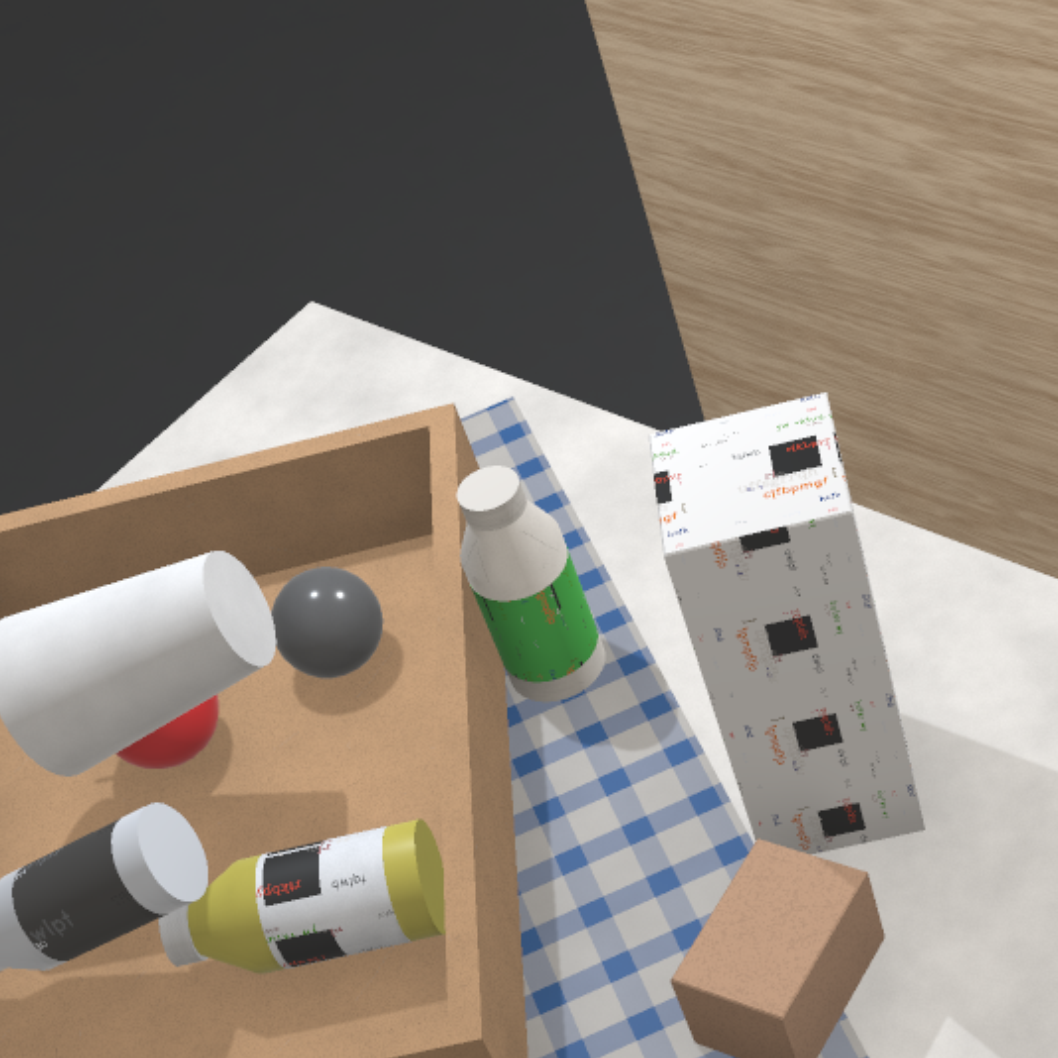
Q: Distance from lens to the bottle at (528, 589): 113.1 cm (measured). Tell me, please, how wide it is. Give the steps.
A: Distance = 113.1 cm, as given
Edge pixels: (477, 600), (574, 564)
Apparent span = √((574 − 477)² + (600 − 564)²) = 103 px
Focal length ≈ 2200 px
Real span = distance × apparent span ÷ focal length = 113.1 × 103 ÷ 2200 = 5.3 cm
